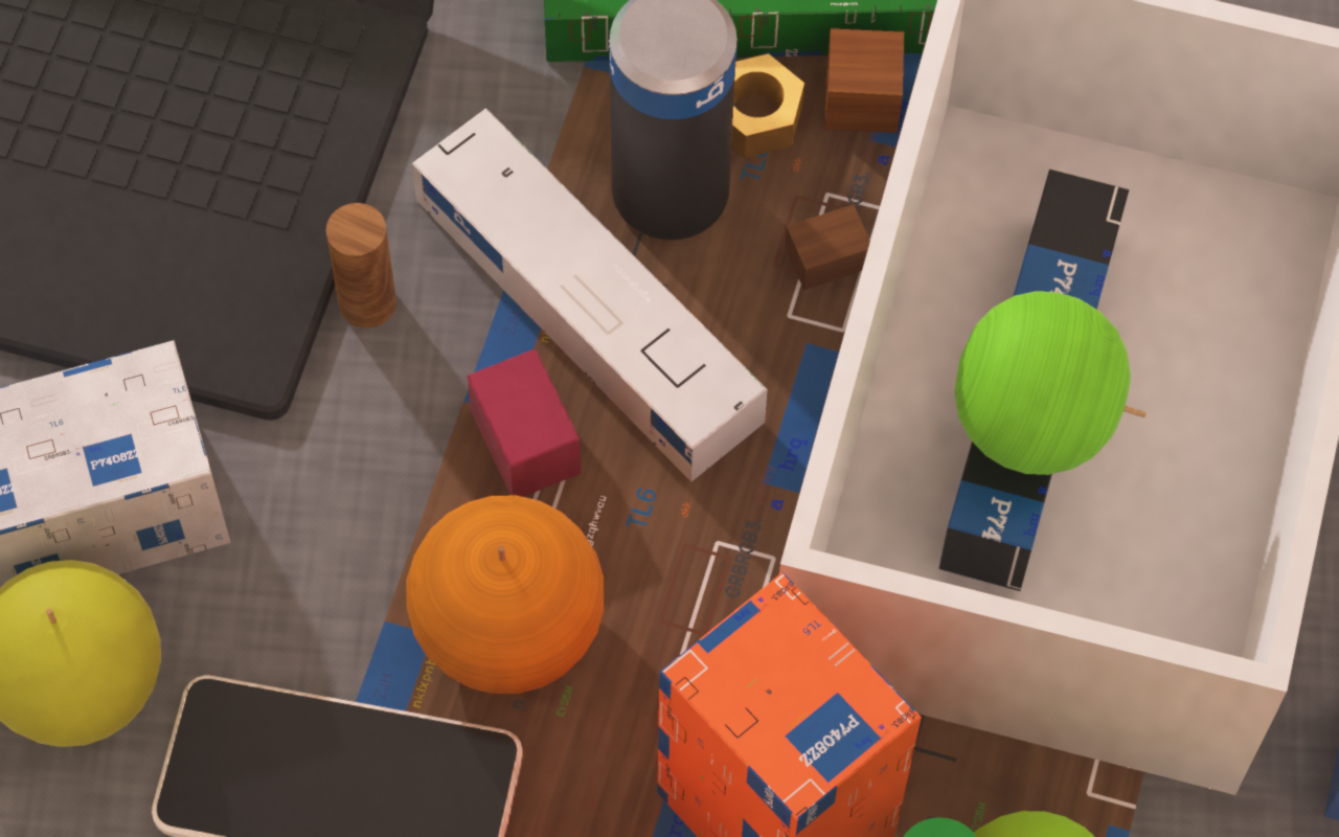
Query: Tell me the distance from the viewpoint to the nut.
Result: Close to 1.5 m.
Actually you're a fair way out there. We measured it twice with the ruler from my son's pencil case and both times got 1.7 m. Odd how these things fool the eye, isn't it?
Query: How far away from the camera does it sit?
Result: You said it's 1.7 m.
